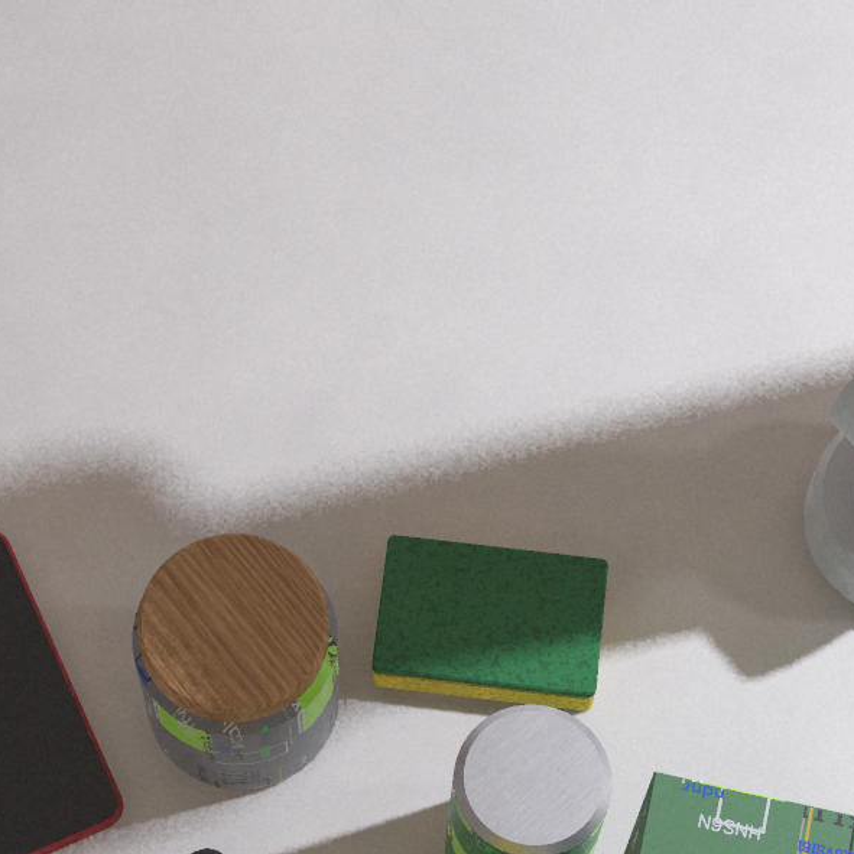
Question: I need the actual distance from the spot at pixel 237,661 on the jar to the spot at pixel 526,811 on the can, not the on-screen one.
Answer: 14 centimeters

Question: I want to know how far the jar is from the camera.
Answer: 112.4 centimeters

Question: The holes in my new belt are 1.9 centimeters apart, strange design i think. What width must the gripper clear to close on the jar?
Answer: 8.7 centimeters

